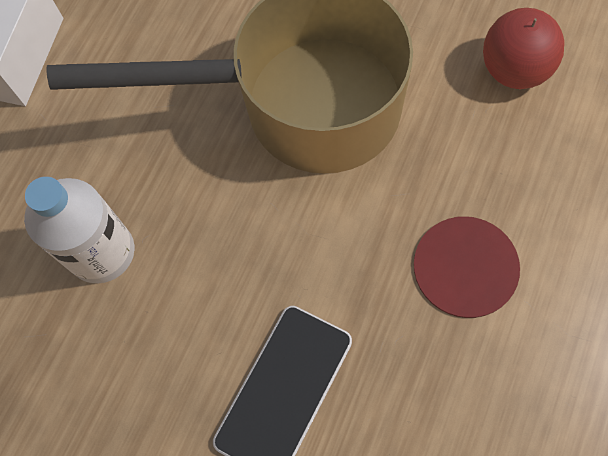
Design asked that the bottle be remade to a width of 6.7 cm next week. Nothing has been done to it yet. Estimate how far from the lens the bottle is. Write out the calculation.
True size ≈ 6.4 cm
Opposite edges: (50, 254), (103, 201)
Size in pixels = sqrt((103 - 50)^2 + (254 - 201)^2) = 75 px
Focal length ≈ 690 px
Depth = focal length * true size / size in pixels = 690 * 6.4 / 75 = 58.9 cm
